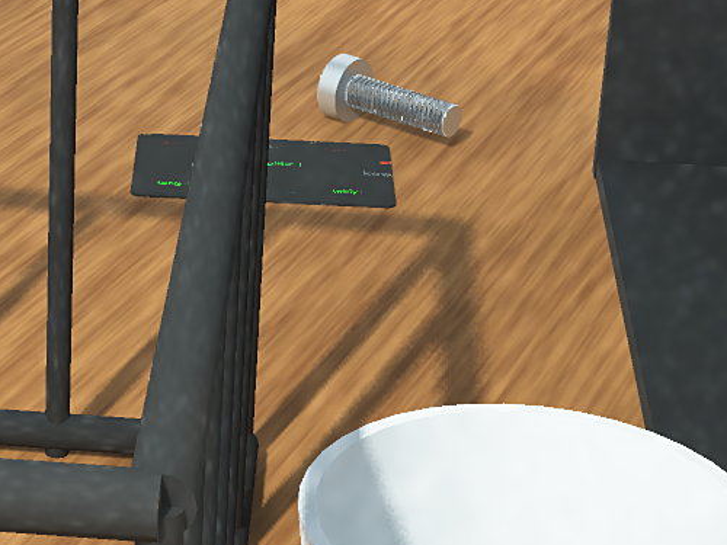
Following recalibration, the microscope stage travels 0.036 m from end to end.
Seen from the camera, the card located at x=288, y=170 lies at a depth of 0.82 m.
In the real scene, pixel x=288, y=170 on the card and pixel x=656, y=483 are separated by 0.37 m, point to point.
